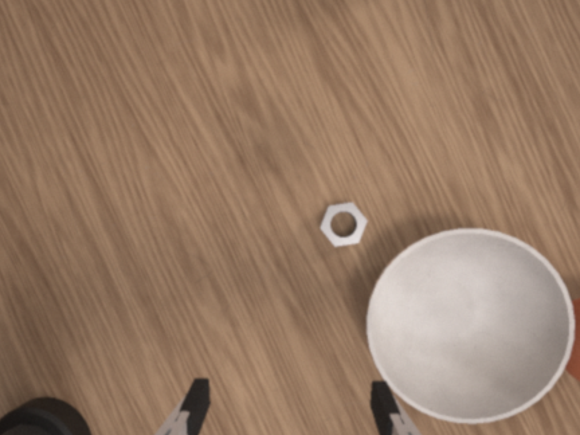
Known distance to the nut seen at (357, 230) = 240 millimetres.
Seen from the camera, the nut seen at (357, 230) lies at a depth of 240 millimetres.
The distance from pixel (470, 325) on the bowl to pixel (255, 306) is 181 millimetres.
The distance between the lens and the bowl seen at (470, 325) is 240 millimetres.
